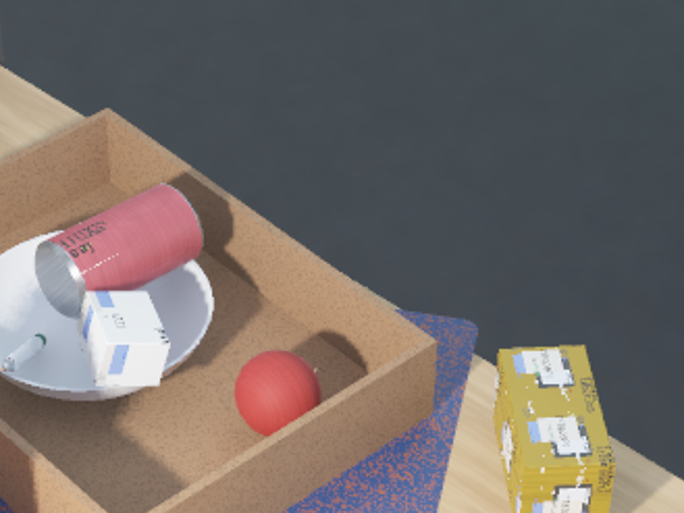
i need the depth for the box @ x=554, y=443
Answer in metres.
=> 1.55 m
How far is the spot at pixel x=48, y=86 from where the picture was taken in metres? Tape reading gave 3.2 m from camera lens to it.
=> 3.2 m
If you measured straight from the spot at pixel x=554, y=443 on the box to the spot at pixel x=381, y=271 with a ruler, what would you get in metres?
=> 1.36 m
